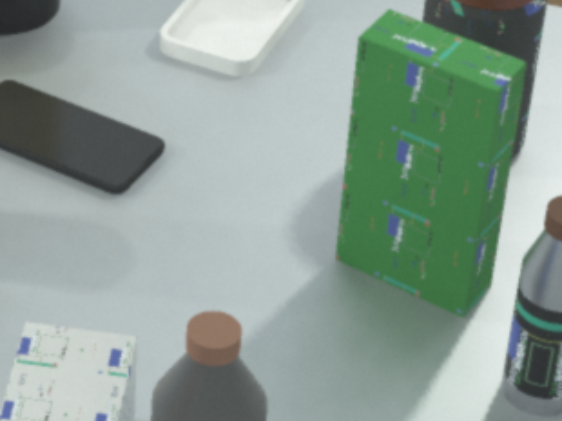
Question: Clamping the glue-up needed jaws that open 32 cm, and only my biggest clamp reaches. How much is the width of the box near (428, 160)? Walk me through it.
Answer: Distance from the camera ≈ 148.8 cm
Opposite edges: (347, 150), (508, 176)
Apparent size = sqrt((508 - 347)^2 + (176 - 150)^2) = 163 px
Focal length ≈ 2310 px
Real size = distance from the camera * apparent size / focal length = 148.8 * 163 / 2310 = 10.5 cm
